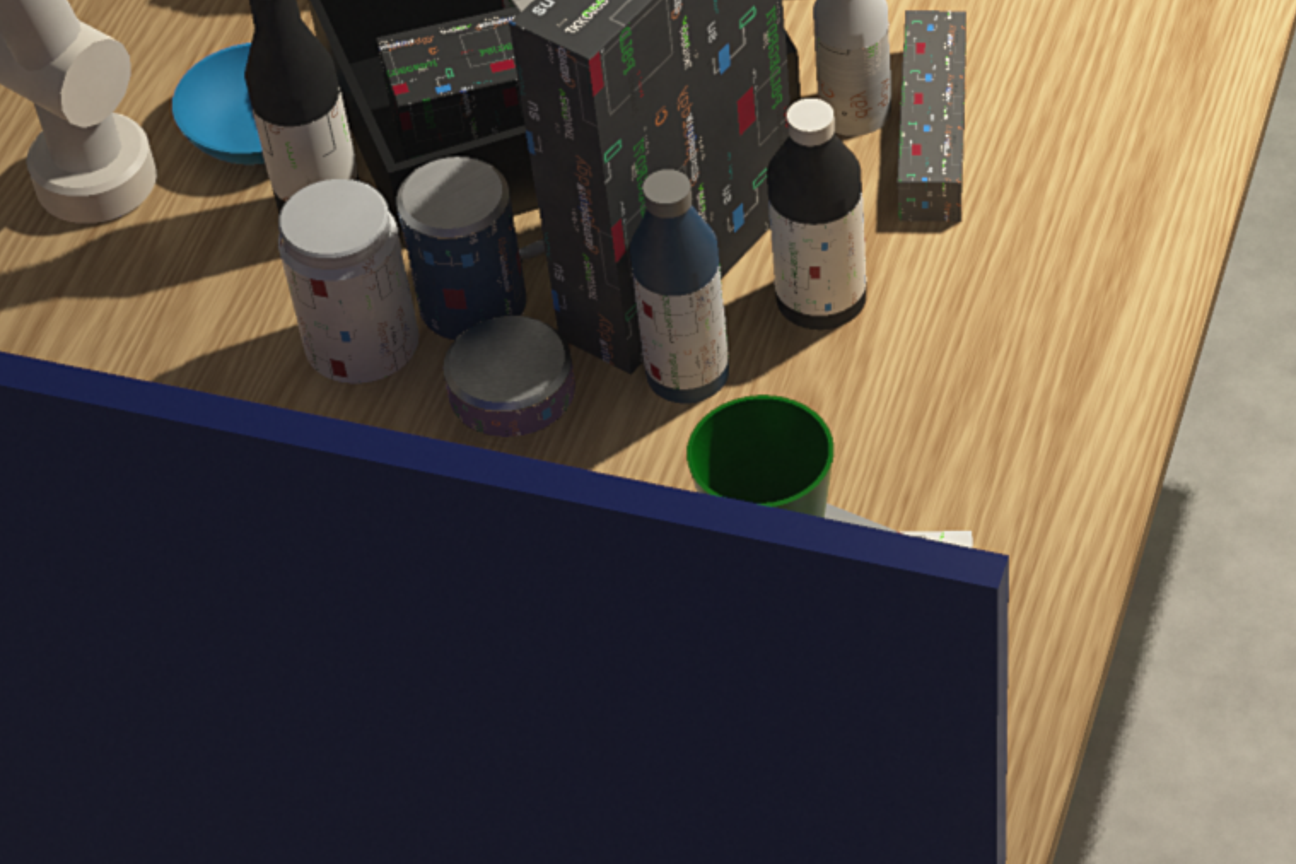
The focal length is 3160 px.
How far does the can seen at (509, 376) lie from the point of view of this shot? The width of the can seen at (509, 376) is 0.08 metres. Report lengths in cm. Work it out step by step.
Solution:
Actual size = 8.0 cm (given)
Endpoints: (446, 387), (570, 366)
Apparent size = √((570 - 446)² + (387 - 366)²) = 126 px
Depth = focal length × actual size / apparent size = 3160 × 8.0 / 126 = 200.6 cm
